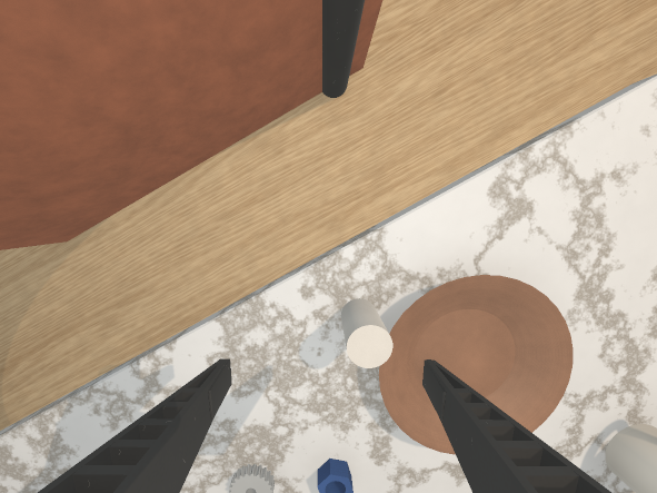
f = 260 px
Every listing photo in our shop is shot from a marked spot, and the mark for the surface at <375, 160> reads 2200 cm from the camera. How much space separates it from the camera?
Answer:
That 2200 cm doesn't fit this picture. I'd estimate 86 cm.
